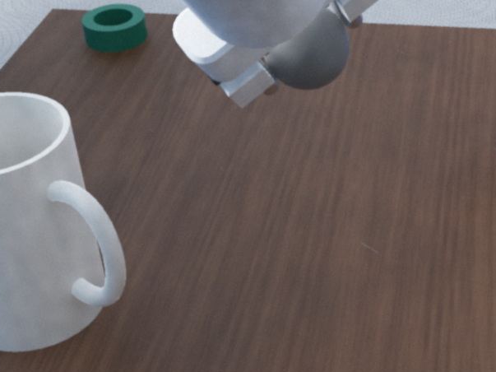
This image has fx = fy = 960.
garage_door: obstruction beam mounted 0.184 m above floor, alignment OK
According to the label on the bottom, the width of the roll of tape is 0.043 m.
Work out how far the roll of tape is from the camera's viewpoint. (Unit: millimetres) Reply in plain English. The depth of the roll of tape is 682 millimetres.
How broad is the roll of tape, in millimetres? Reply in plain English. The roll of tape has a width of 43 millimetres.
